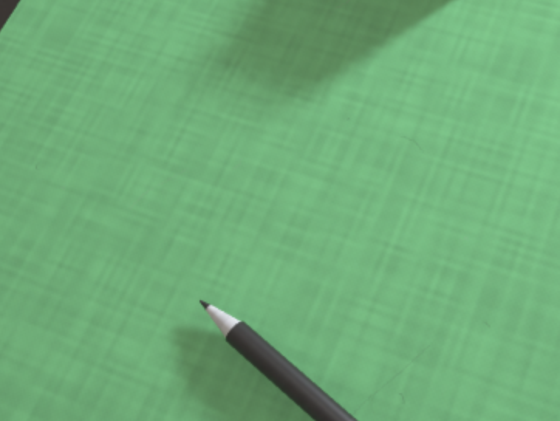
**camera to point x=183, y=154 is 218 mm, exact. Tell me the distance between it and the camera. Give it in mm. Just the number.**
218

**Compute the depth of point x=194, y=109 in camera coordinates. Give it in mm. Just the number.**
224

